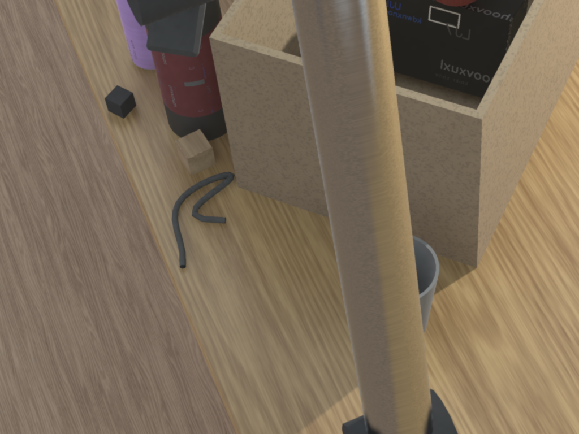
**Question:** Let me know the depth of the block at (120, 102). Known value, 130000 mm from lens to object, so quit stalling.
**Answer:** 130000 mm can't be right. It looks like about 1488 mm.

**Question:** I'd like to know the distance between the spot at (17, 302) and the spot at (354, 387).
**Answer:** 1084 mm

